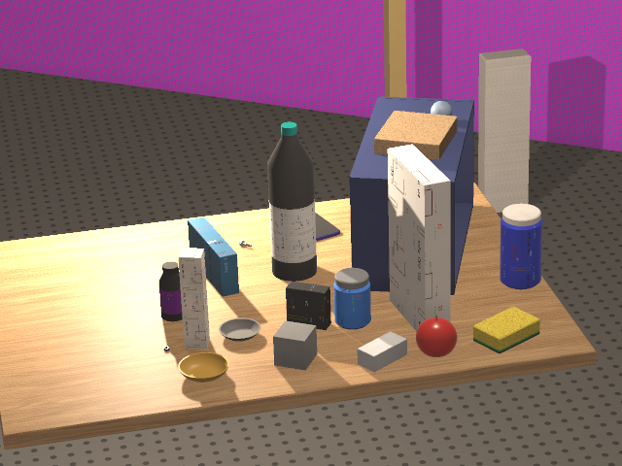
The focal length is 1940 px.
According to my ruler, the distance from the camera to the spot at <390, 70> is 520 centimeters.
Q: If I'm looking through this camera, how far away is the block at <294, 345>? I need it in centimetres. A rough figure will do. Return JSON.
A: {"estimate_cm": 301}
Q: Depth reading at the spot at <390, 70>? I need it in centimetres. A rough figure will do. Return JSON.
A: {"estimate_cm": 520}
